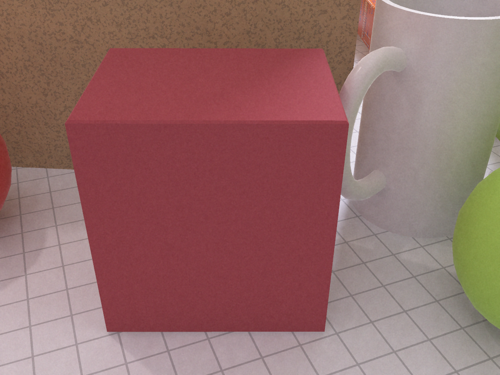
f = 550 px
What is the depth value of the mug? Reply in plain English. Estimated at 24.1 centimetres.
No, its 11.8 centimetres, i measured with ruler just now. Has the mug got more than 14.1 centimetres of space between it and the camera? No.
